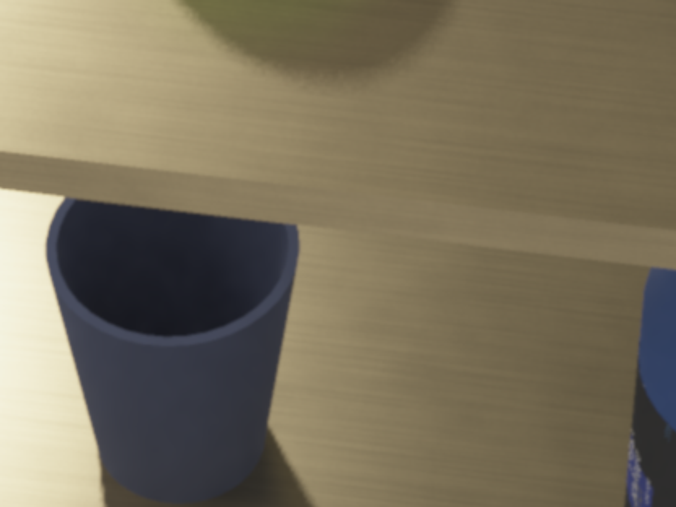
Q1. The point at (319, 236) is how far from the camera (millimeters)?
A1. 1247mm

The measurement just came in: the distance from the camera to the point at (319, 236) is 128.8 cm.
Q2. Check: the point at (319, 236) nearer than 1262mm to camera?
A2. no

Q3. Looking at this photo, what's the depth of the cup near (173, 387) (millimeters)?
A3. 1171mm

